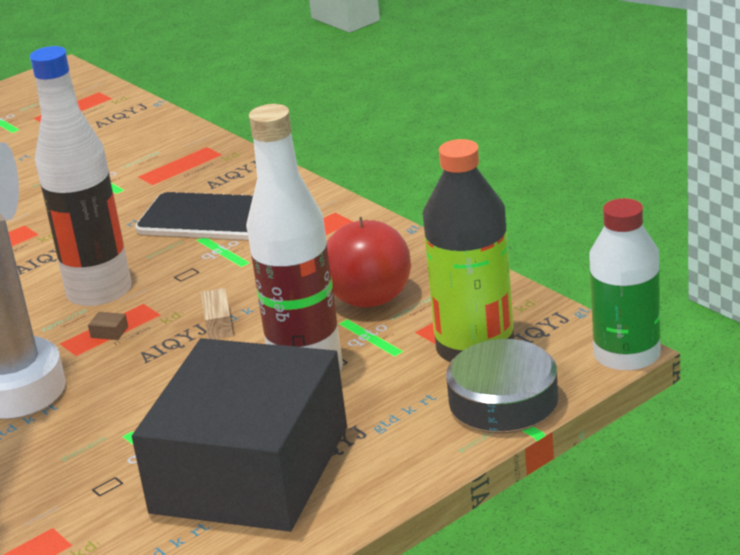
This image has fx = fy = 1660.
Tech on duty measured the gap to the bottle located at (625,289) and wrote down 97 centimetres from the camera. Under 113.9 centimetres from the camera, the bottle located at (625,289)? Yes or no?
Yes.

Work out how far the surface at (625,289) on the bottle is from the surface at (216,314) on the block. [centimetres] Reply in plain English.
Straight line: 26.9 centimetres.

